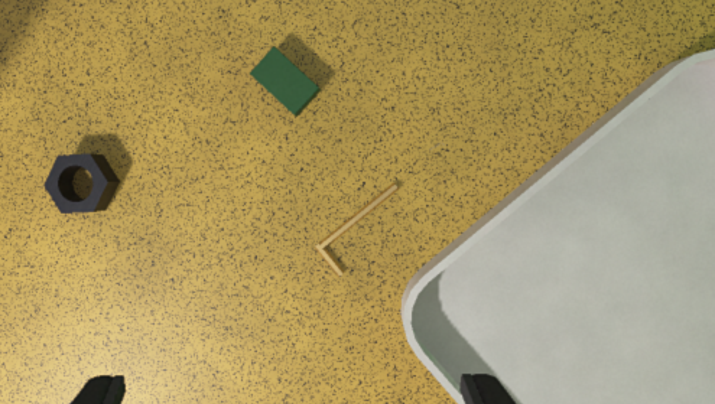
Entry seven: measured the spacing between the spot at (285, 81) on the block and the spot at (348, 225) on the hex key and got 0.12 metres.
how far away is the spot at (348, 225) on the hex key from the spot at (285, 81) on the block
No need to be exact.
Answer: 0.12 metres
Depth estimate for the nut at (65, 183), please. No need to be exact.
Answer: ~0.46 metres
